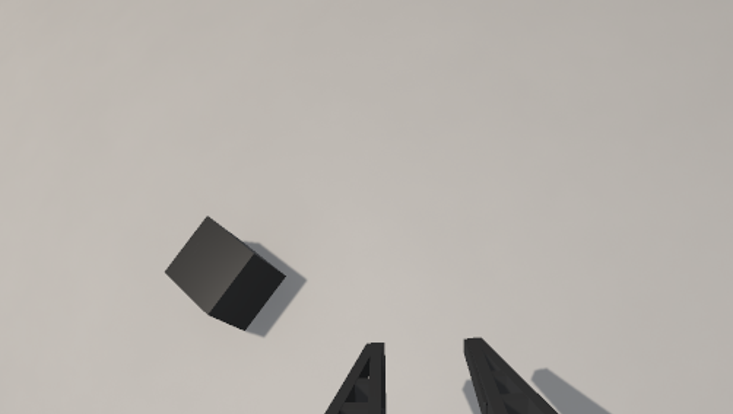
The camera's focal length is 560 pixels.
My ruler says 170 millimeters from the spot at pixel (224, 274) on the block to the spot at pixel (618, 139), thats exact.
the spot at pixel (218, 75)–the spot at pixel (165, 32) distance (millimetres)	69
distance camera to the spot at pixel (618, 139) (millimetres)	216
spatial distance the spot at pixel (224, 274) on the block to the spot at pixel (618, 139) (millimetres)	170
